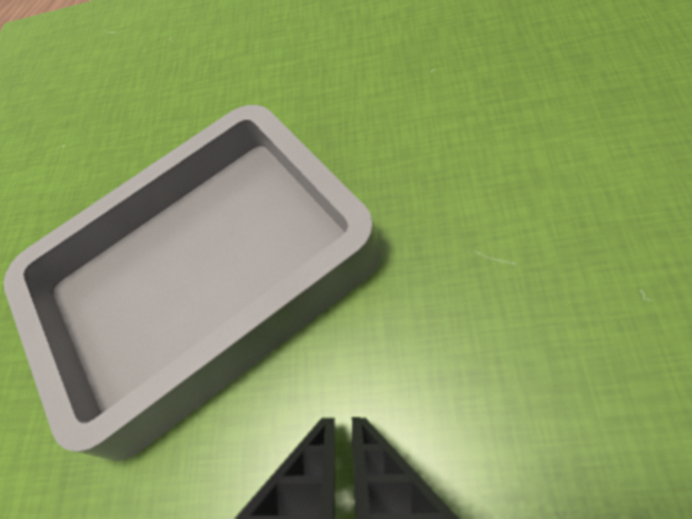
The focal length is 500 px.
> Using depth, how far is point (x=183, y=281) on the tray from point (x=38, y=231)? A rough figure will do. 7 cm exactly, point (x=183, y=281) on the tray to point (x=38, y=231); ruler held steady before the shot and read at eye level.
7 cm
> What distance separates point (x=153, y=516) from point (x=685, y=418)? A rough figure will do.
12 cm
